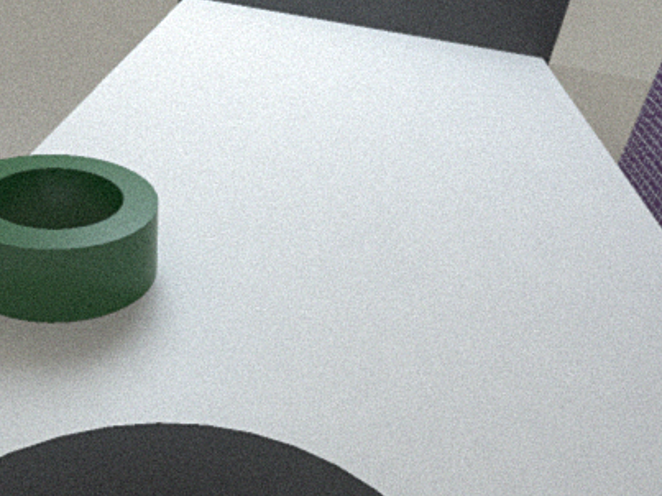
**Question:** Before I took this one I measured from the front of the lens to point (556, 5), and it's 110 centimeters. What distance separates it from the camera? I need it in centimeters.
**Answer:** 110 cm.

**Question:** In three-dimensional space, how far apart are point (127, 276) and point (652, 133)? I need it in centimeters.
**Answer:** 96.3 cm.

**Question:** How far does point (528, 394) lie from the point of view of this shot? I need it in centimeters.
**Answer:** 42 cm.

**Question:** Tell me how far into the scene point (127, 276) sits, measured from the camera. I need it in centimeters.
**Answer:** 41.9 cm.

